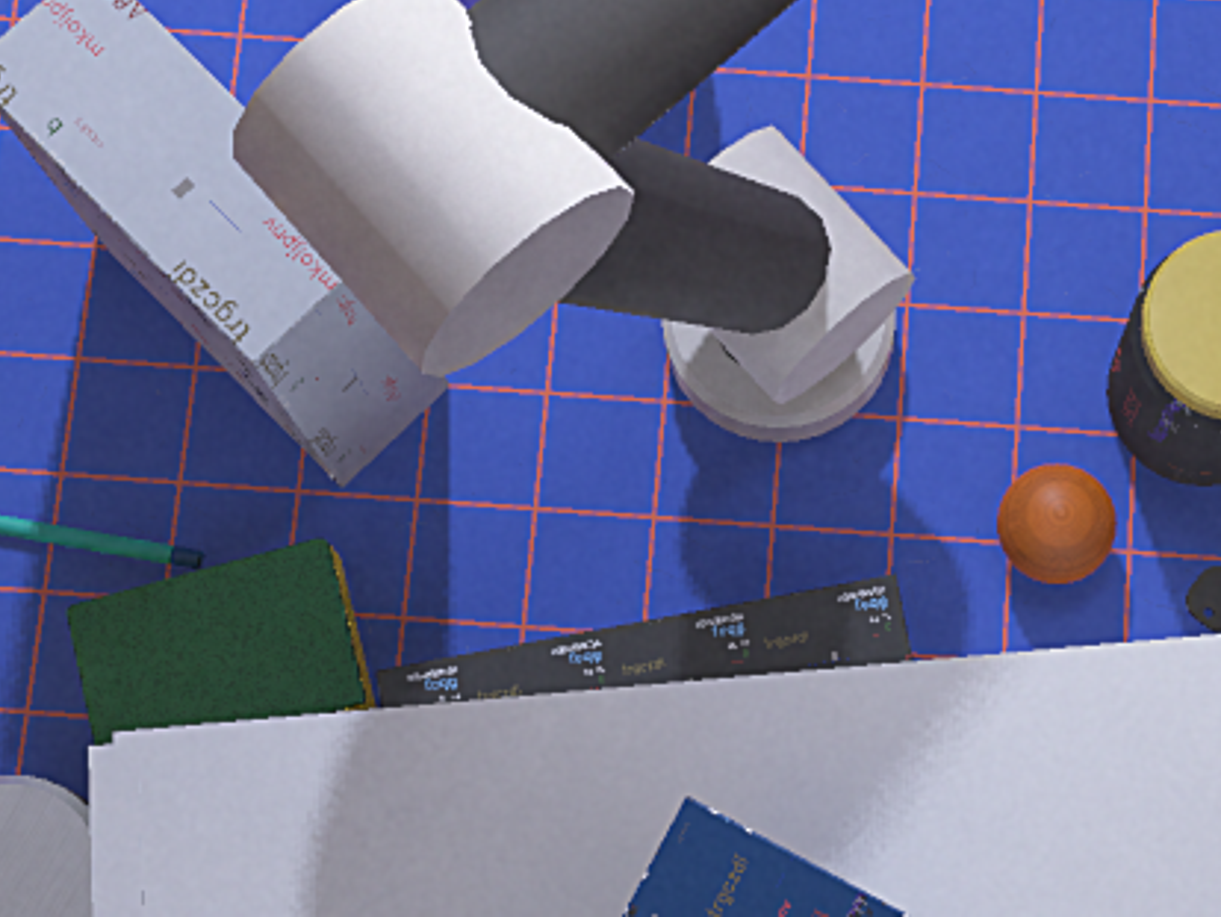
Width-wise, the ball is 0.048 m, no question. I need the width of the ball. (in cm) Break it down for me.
True size = 4.8 cm (as stated)
No estimate is needed, so the answer is 4.8 cm.
